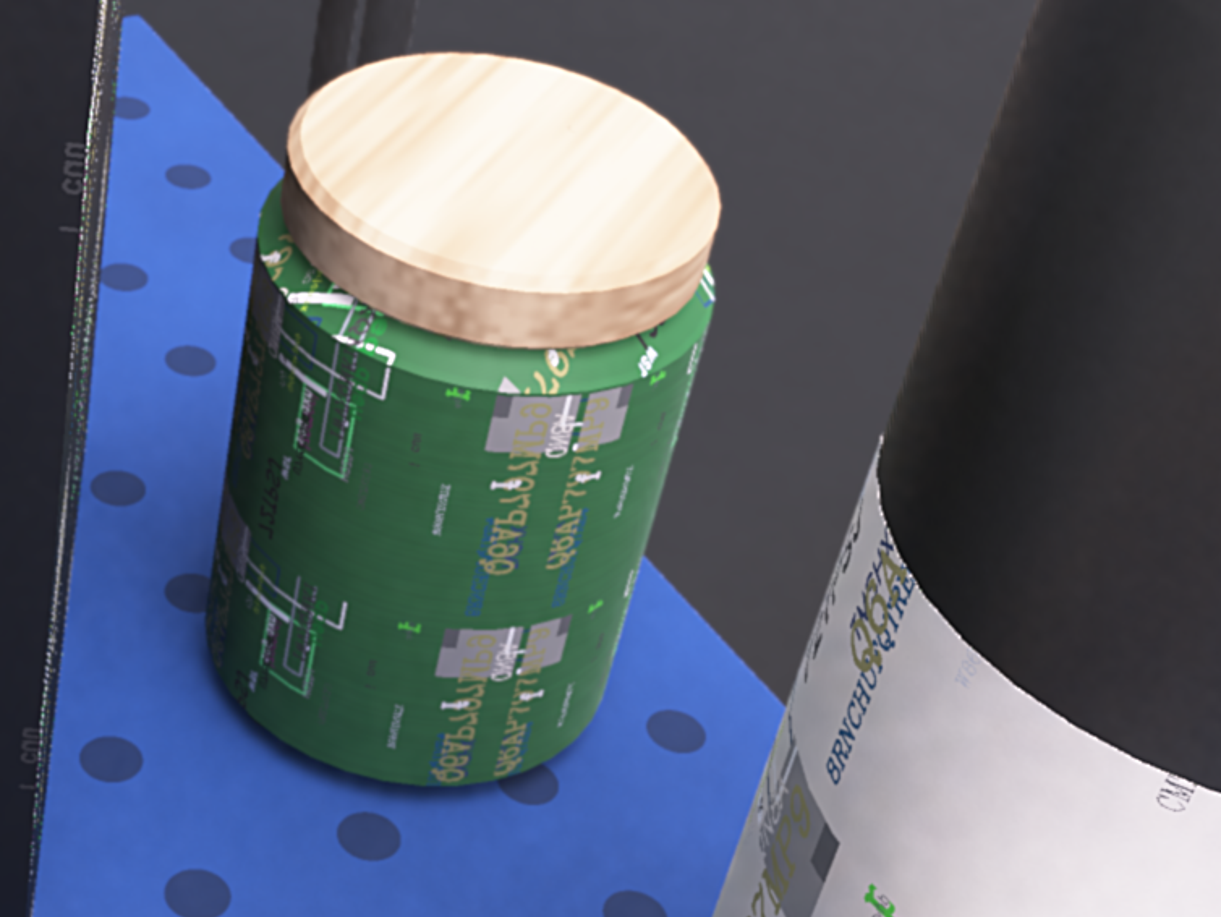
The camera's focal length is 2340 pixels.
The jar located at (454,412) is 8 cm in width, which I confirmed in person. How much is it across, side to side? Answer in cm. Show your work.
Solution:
Actual size = 8.0 cm (your figure)
No estimate is needed, so the answer is 8.0 cm.
